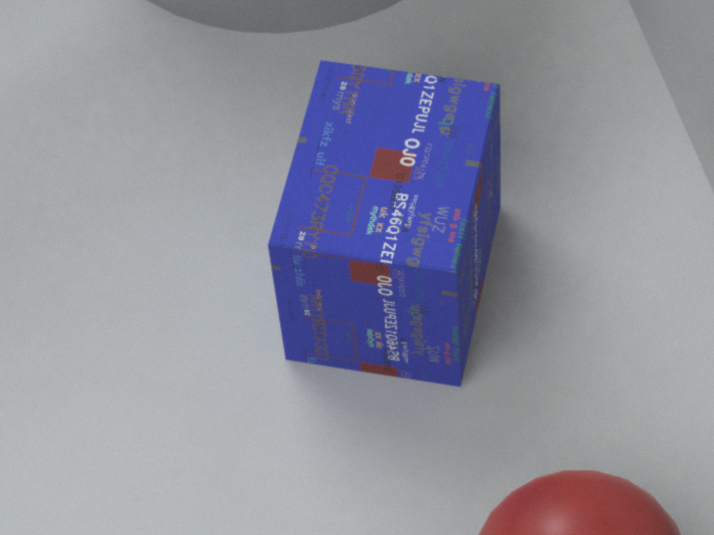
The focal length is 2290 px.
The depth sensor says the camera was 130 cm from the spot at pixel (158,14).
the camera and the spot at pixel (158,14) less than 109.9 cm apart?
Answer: No.
